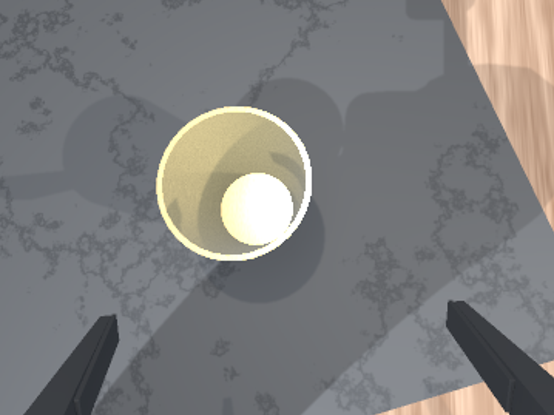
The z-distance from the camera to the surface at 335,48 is 14.3 inches.
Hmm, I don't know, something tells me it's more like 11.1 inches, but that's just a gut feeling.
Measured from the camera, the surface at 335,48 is 14.3 inches away.
